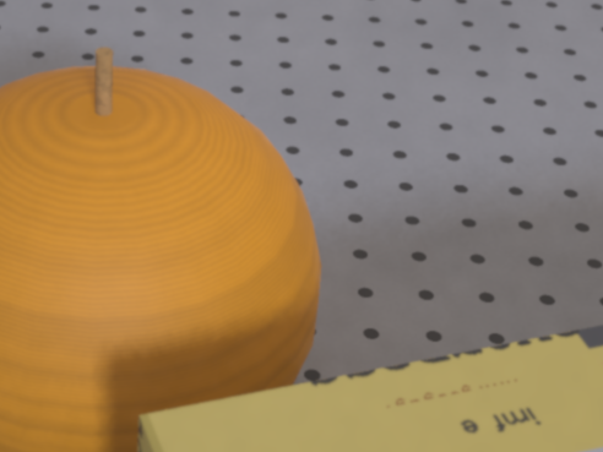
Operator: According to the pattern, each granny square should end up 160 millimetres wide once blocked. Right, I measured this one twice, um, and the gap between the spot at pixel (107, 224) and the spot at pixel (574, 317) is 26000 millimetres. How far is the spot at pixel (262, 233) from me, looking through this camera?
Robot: approx. 214 millimetres
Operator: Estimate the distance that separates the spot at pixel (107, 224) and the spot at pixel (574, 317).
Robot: That 26000 millimetres doesn't fit this picture. I'd estimate 117 millimetres.
